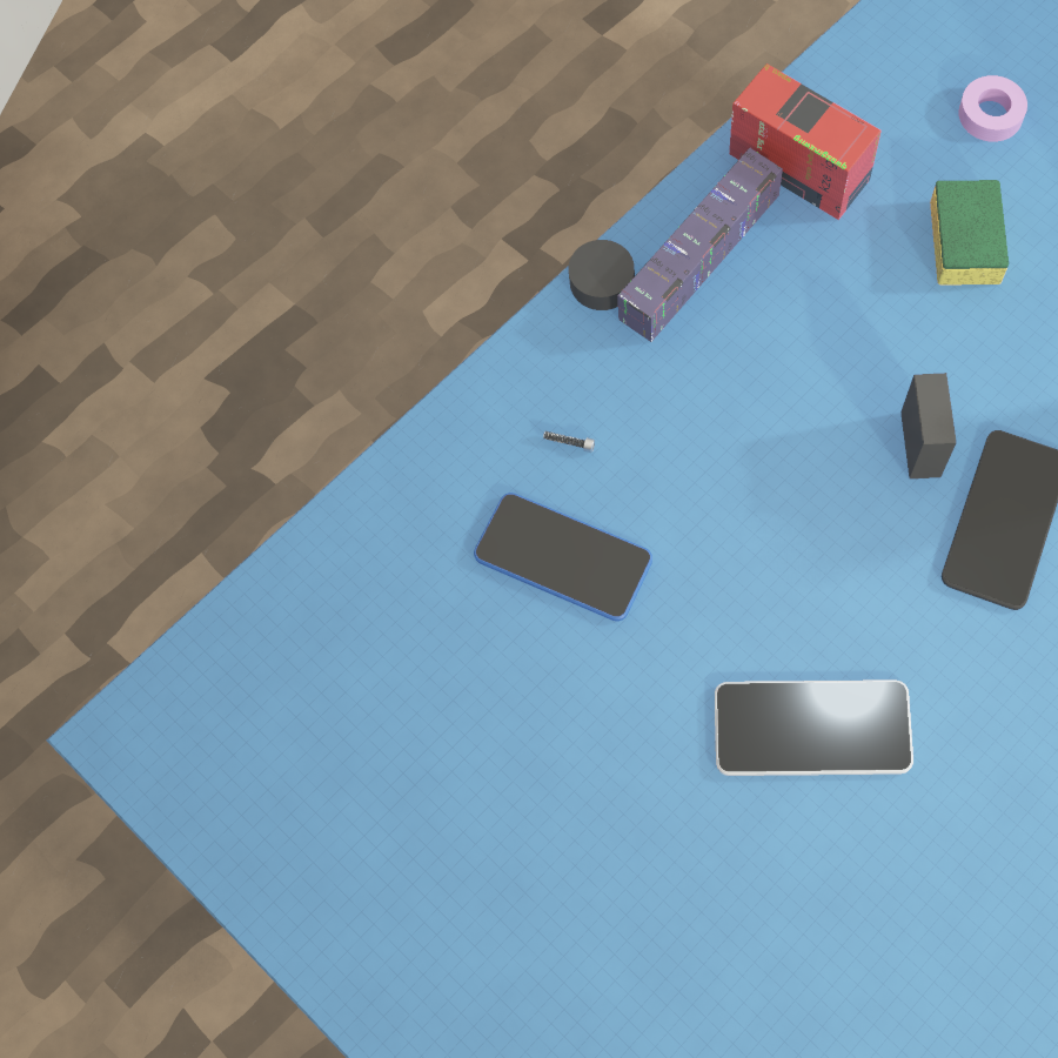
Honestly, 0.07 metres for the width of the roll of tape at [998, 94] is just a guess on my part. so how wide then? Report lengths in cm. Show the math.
Depth ≈ 144.1 cm
Opposite edges: (962, 98), (1023, 118)
Size in pixels = √((1023 − 962)² + (118 − 98)²) = 64 px
Focal length ≈ 1510 px
True size = depth × size in pixels / focal length = 144.1 × 64 / 1510 = 6.1 cm
